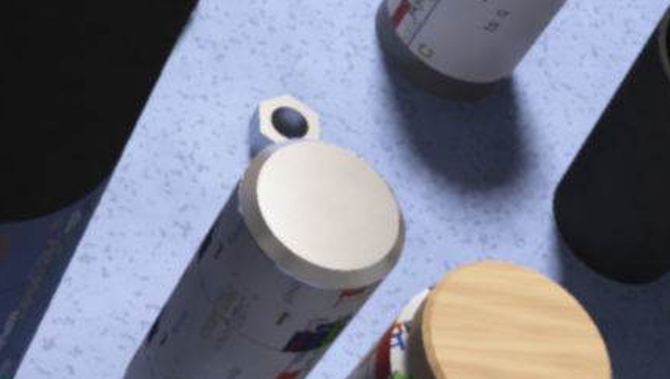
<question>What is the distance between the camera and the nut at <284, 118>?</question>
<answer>Roughly 64.6 cm from the viewpoint.</answer>
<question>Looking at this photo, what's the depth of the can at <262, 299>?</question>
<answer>Its depth is about 45.9 cm.</answer>
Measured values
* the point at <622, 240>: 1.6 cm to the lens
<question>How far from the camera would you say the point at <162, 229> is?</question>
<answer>Around 59.9 cm.</answer>
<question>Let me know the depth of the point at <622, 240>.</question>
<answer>1.6 cm can't be right. It looks like about 65 cm.</answer>
